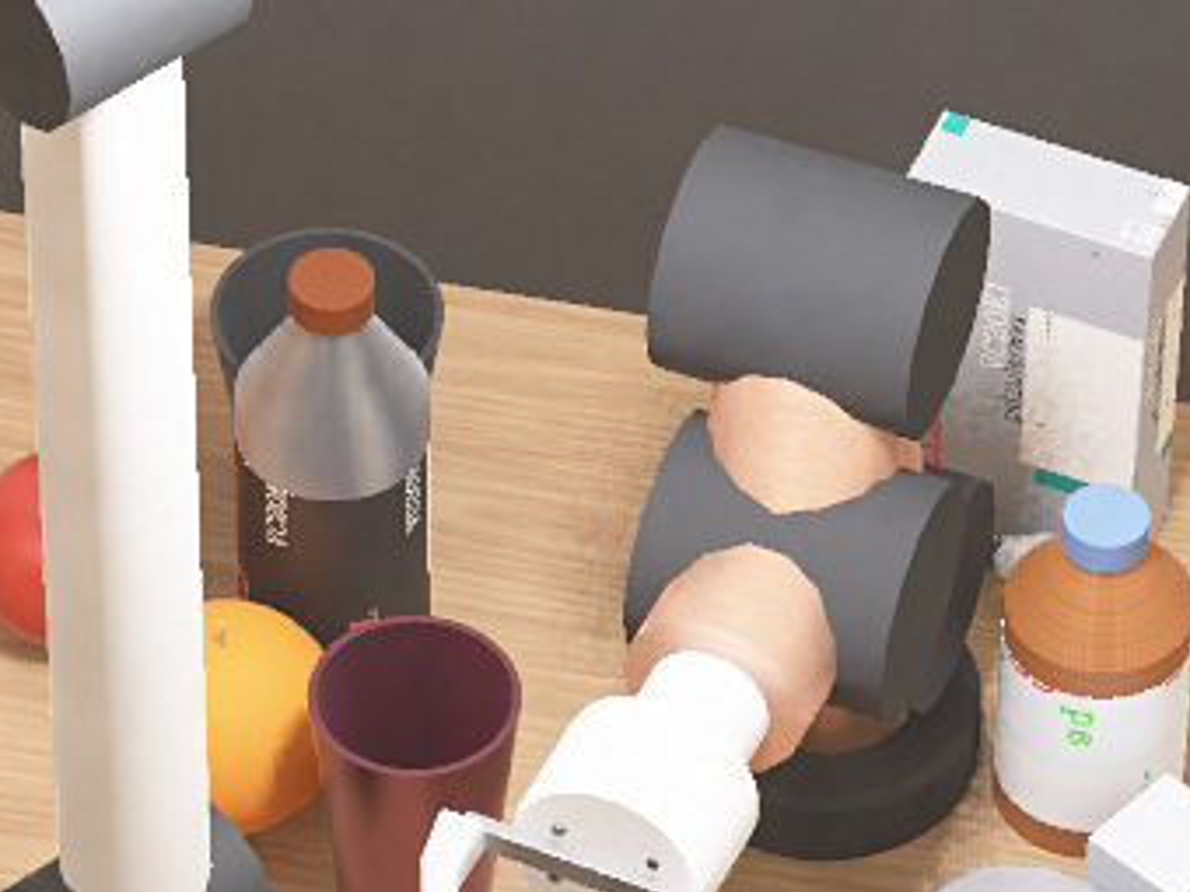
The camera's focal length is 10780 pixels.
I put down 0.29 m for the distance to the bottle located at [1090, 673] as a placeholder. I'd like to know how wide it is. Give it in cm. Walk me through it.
Depth ≈ 375.5 cm
Edge pixels: (999, 665), (1187, 677)
Span in pixels = sqrt((1187 - 999)^2 + (677 - 665)^2) = 188 px
Actual span = depth * span in pixels / focal length = 375.5 * 188 / 10780 = 6.5 cm
